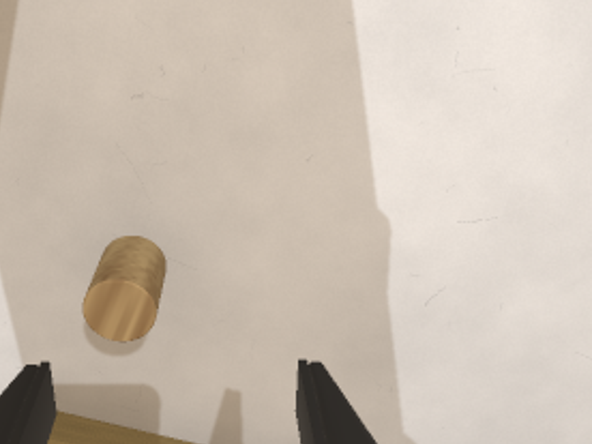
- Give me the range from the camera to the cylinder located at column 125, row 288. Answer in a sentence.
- The distance between the lens and the cylinder located at column 125, row 288 is 177 mm.
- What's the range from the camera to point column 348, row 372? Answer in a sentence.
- Seen from the camera, point column 348, row 372 lies at a depth of 233 mm.
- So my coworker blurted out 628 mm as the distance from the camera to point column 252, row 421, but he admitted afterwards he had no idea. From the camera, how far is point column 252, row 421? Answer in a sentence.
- The z-distance from the camera to point column 252, row 421 is 241 mm.
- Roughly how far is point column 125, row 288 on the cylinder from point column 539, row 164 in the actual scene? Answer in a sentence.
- The direct distance between point column 125, row 288 on the cylinder and point column 539, row 164 works out to 133 mm.
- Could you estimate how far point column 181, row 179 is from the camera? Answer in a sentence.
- Relative to the camera, point column 181, row 179 sits at a depth of 194 mm.
